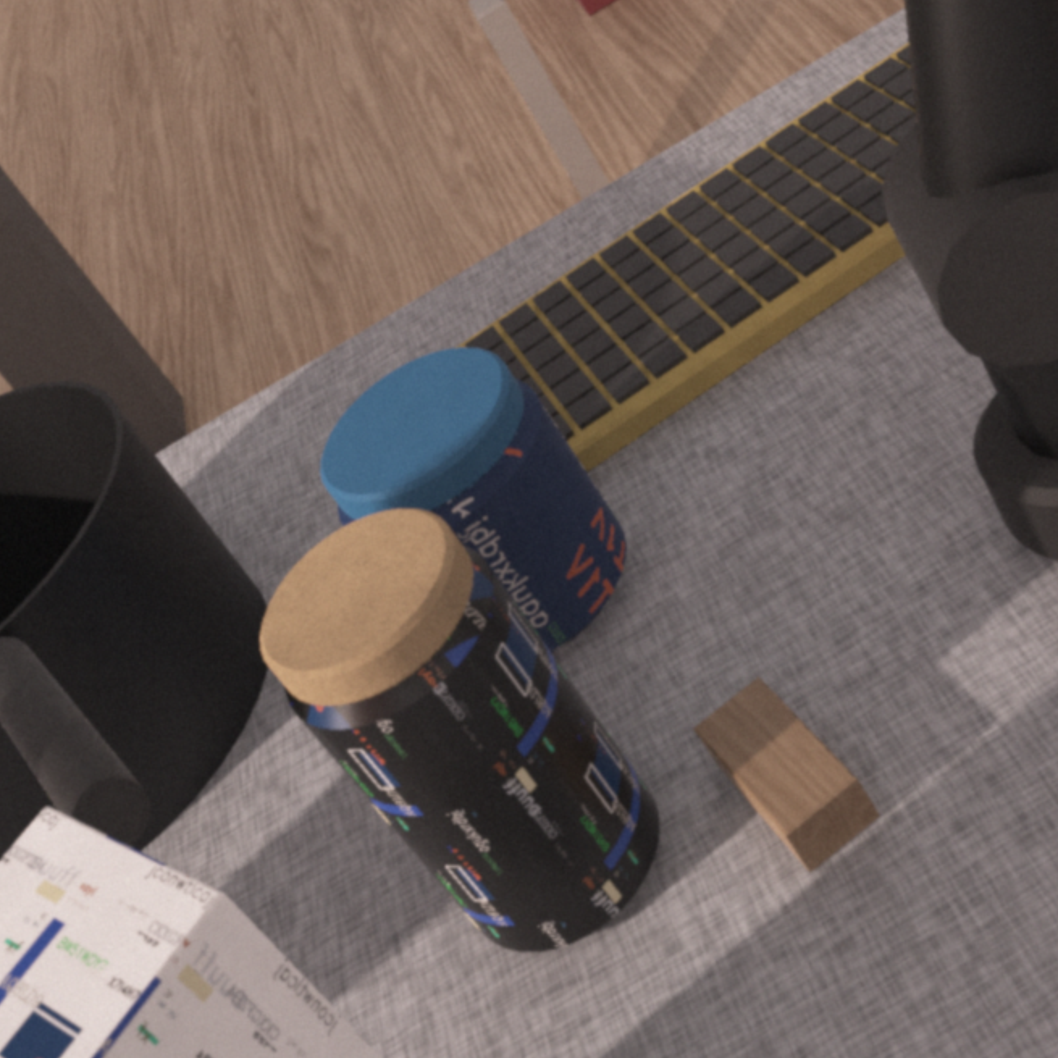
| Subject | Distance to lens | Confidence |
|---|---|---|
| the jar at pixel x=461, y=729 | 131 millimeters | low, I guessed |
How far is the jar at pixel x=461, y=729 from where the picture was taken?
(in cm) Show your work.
Physical size ≈ 6.8 cm
Edge pixels: (370, 802), (556, 663)
Size in the image = √((556 − 370)² + (802 − 663)²) = 232 px
Focal length ≈ 1830 px
Depth = focal length × physical size ÷ size in the image = 1830 × 6.8 ÷ 232 = 53.6 cm
